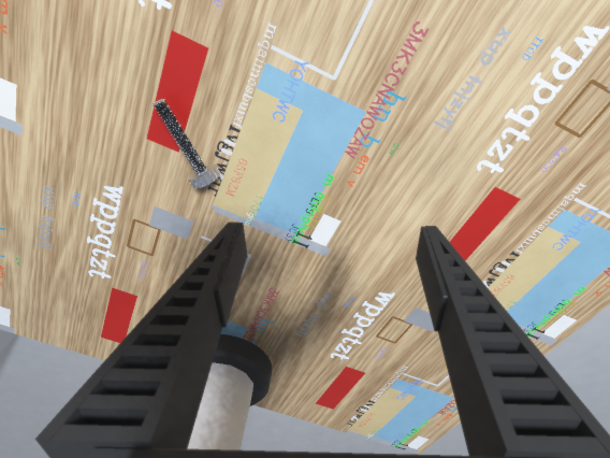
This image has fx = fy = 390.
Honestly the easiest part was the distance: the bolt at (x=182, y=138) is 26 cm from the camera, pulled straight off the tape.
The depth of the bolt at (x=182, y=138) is 26 cm.
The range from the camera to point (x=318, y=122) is 25.7 cm.
